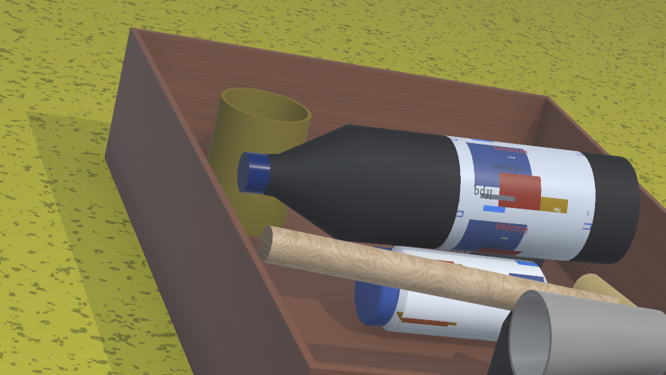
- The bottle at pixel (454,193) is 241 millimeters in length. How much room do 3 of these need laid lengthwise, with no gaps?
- 723 millimeters
